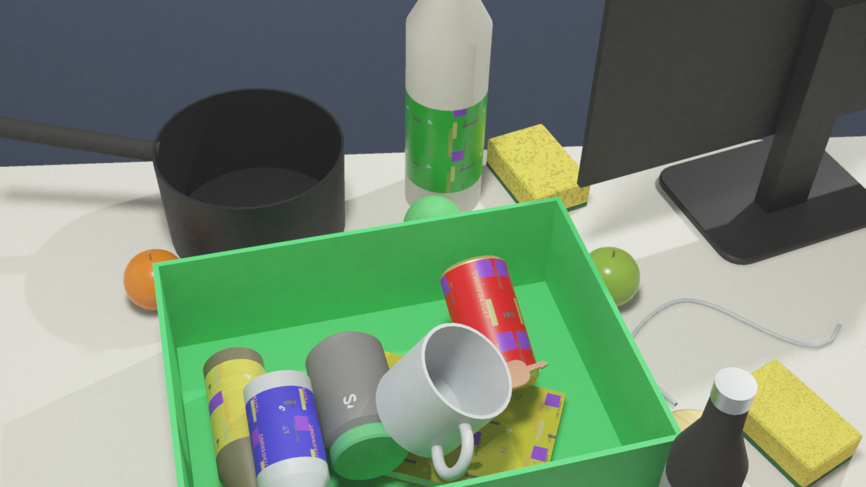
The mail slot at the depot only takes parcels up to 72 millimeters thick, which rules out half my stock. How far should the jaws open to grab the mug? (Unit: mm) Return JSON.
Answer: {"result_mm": 117}
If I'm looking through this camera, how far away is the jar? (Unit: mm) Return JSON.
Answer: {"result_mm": 920}
